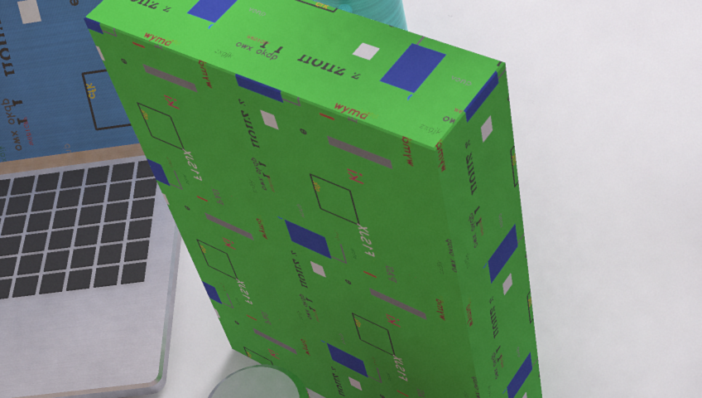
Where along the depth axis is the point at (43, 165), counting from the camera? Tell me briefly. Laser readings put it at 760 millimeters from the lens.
760 millimeters, as you mentioned.
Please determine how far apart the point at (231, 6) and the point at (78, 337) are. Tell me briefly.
Straight line: 273 millimeters.
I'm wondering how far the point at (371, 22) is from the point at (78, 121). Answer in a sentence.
It comes to 352 millimeters.
